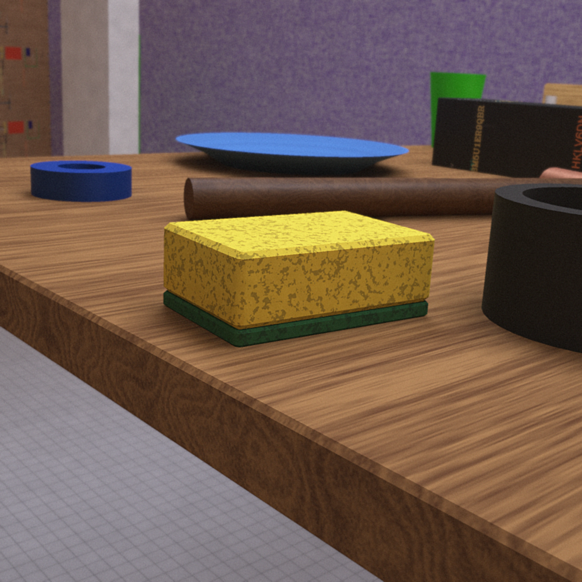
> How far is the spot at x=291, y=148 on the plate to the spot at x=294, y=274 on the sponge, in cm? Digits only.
60.7
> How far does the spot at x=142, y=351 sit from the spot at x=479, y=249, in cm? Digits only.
23.7
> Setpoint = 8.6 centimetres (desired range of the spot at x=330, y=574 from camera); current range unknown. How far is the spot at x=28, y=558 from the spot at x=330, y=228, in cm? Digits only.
131.7
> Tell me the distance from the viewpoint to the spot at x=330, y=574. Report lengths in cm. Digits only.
143.9
